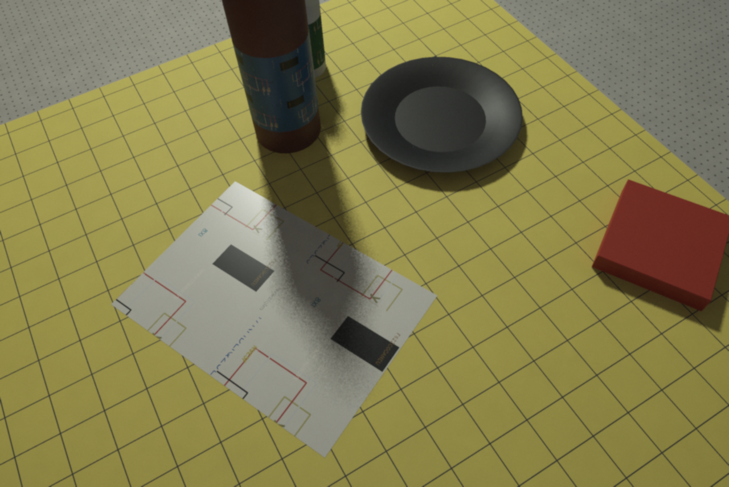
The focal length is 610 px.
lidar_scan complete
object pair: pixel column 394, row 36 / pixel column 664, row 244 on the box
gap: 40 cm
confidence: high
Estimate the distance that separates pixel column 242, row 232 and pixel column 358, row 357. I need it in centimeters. Roughly 17.4 cm
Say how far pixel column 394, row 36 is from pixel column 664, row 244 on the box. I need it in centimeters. 40 cm
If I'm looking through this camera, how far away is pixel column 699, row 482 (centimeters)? Roughly 45.4 cm
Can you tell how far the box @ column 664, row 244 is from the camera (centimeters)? Roughly 54.6 cm
